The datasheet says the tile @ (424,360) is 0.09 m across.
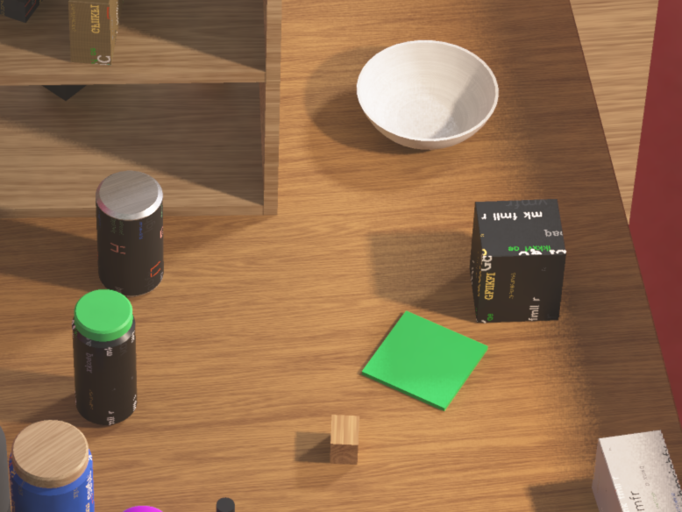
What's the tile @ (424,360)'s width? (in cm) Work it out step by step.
Real size = 9.0 cm (your figure)
Answer: 9.0 cm
